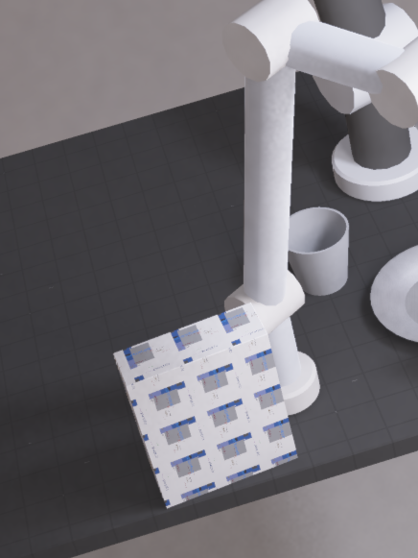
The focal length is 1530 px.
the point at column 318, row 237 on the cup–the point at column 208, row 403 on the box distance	0.4 m
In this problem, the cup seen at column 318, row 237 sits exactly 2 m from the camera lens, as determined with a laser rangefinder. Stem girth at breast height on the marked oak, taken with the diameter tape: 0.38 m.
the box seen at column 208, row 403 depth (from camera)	1.7 m
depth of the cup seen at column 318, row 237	2 m
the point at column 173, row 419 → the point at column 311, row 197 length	0.6 m
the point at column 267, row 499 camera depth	2.9 m
